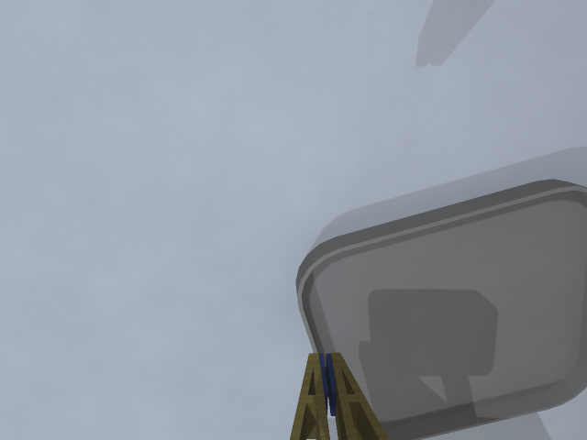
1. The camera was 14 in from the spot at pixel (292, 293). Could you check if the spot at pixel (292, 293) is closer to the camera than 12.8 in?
No
